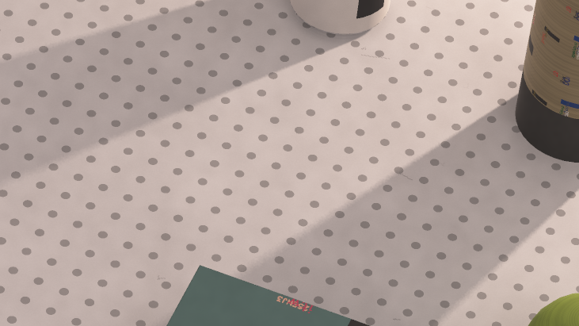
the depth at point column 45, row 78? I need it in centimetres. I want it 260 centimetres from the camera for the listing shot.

The distance from the camera to point column 45, row 78 is 236 centimetres.

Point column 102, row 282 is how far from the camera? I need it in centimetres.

In camera coordinates, point column 102, row 282 has a depth of 225 centimetres.

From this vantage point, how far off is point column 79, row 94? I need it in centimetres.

The distance between the lens and point column 79, row 94 is 235 centimetres.

